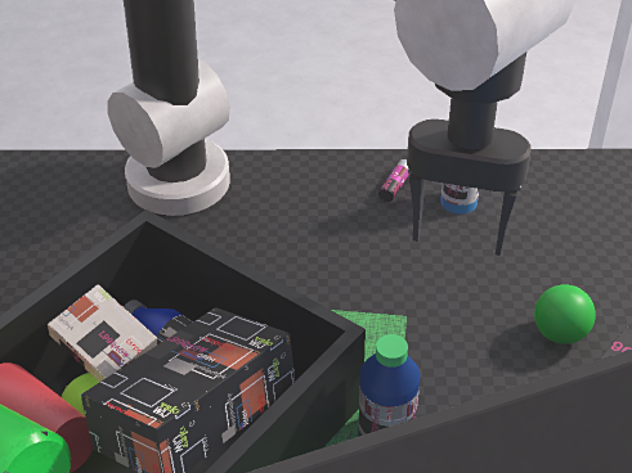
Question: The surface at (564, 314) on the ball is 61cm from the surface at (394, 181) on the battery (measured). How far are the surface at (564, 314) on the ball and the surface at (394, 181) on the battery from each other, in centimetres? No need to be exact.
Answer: 61

